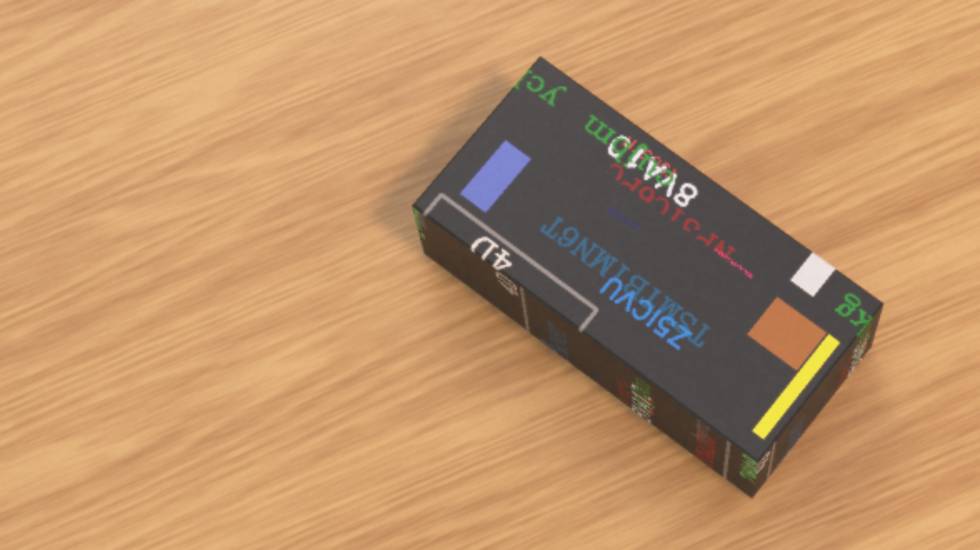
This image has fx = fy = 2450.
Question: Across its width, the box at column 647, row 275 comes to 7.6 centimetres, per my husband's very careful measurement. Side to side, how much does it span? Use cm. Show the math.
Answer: True size ≈ 7.6 cm (your figure)
So the width is 7.6 cm.
